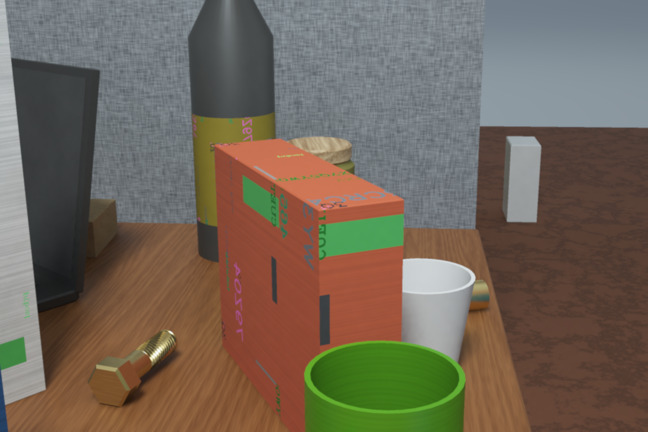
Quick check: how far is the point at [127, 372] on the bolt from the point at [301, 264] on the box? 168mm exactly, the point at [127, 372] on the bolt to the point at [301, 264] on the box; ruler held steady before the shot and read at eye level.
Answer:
168mm
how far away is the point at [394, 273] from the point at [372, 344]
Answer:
67mm
